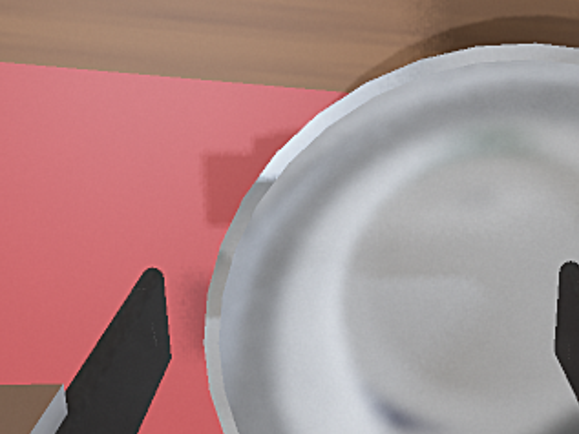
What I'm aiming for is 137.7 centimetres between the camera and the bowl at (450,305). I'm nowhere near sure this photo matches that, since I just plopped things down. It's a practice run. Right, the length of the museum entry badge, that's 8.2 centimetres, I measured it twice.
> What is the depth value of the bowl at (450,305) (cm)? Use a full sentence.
The camera sees the bowl at (450,305) at a depth of 18.3 centimetres.
